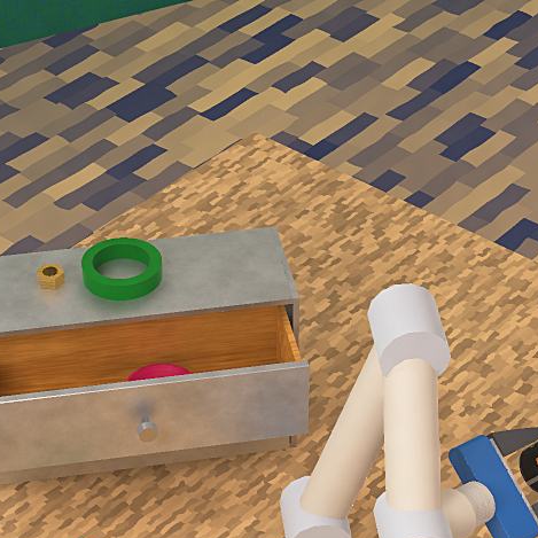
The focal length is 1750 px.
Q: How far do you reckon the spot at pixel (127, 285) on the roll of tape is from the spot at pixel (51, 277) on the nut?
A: Roughly 0.11 metres
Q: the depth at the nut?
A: Roughly 2.27 metres
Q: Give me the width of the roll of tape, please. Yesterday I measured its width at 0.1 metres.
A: 0.1 metres
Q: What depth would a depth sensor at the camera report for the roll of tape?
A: Roughly 2.18 metres
